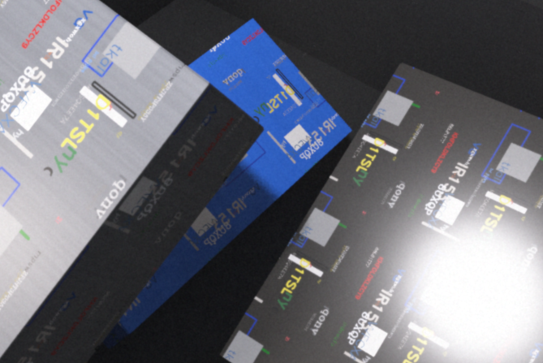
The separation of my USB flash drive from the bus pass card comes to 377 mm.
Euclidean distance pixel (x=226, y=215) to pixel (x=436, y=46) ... 183 mm
